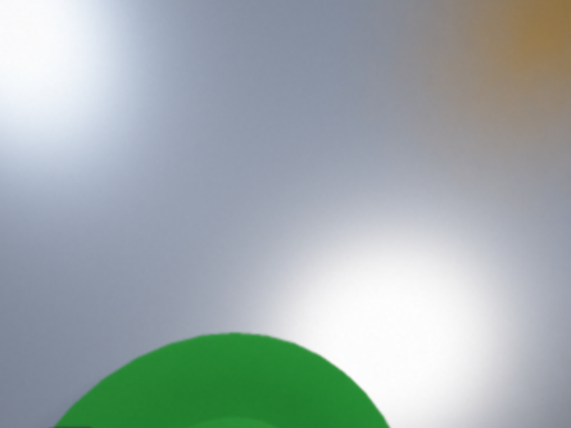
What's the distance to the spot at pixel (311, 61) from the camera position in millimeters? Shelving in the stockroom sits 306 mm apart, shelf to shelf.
403 mm.

